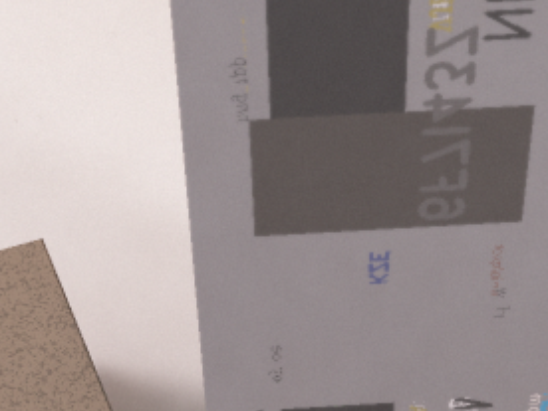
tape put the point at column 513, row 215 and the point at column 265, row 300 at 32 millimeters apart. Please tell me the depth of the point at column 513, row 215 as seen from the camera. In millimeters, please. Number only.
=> 191
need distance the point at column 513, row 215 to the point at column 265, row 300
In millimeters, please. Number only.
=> 32
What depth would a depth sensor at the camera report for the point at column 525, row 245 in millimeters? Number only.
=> 194
